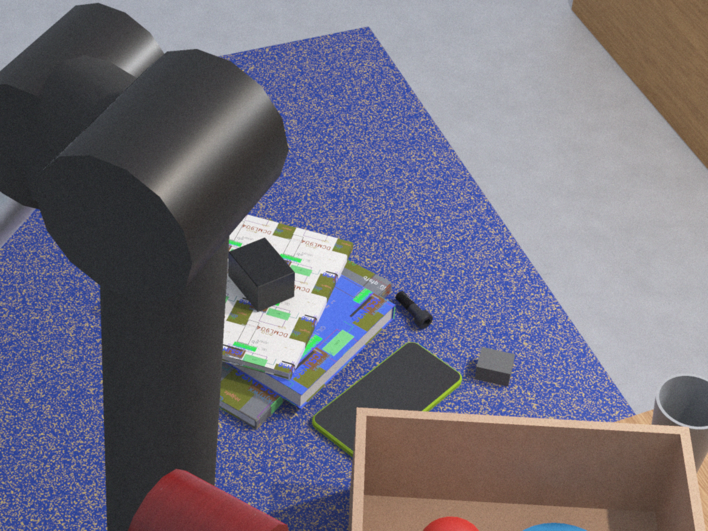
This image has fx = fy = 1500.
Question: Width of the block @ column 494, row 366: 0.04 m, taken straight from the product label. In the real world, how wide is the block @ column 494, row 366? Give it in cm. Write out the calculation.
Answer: Actual size = 4.0 cm (your figure)
There's nothing to calculate: the width is 4.0 cm.
